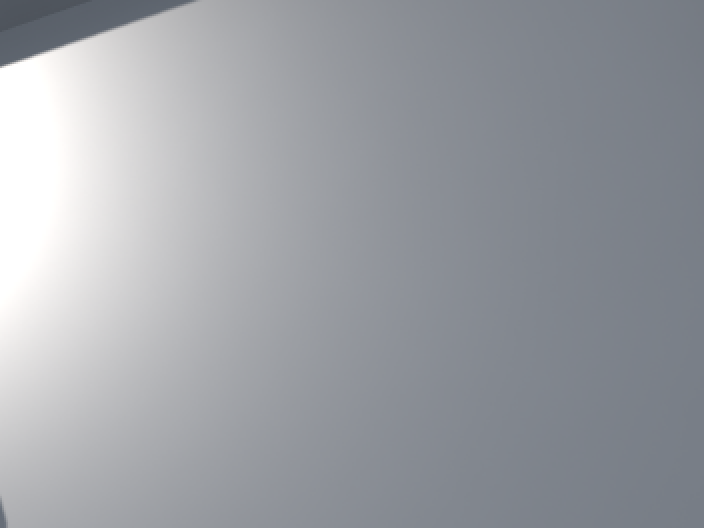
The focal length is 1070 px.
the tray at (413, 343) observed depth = 22.9 cm.
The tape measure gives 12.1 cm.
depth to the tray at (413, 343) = 12.1 cm.
